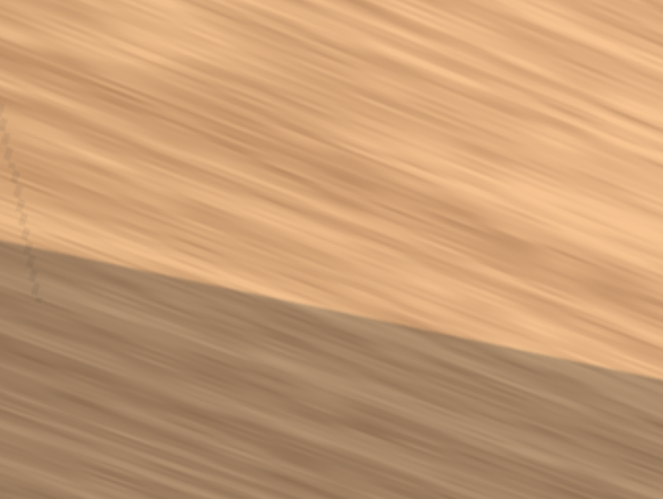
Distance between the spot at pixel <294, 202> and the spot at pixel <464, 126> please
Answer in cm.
2.1cm
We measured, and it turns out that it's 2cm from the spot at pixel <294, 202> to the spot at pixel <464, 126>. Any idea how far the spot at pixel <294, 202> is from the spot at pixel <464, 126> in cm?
2cm
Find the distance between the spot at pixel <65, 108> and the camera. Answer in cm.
11.6cm
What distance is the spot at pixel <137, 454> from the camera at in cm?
12.6cm
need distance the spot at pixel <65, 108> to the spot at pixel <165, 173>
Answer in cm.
1.2cm
